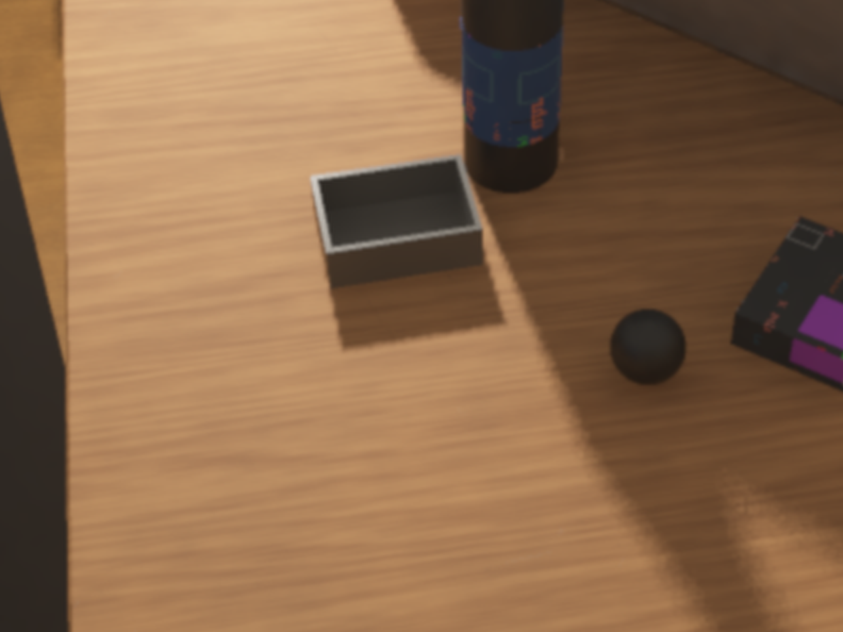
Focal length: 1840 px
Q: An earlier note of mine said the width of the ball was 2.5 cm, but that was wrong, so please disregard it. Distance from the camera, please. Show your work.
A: True size ≈ 4.2 cm
Endpoints: (609, 346), (686, 346)
Size in the image = 686 - 609 = 77 px
Depth = focal length × true size / size in the image = 1840 × 4.2 / 77 = 100.4 cm
